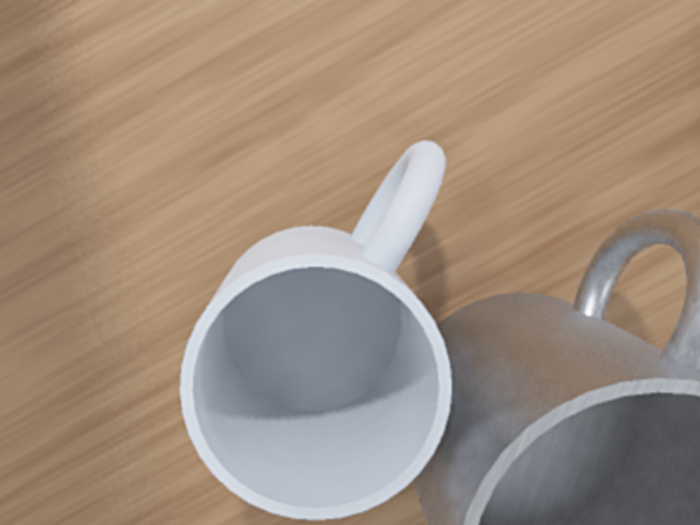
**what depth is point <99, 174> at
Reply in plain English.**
Measured from the camera, point <99, 174> is 27.1 centimetres away.

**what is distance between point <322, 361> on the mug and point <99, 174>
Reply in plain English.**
The vector from point <322, 361> on the mug to point <99, 174> has a length of 10 centimetres.

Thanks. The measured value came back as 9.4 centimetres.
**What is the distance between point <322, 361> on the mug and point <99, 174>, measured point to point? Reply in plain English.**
In the real scene, point <322, 361> on the mug and point <99, 174> are separated by 9.4 centimetres, point to point.

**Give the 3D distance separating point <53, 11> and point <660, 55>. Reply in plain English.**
Measured point to point, point <53, 11> and point <660, 55> are 19.3 centimetres apart.

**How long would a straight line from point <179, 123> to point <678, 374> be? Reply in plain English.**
Measured in 3D, the distance from point <179, 123> to point <678, 374> is 16.2 centimetres.

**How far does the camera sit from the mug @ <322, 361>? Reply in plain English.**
The distance from the camera to the mug @ <322, 361> is 26.2 centimetres.

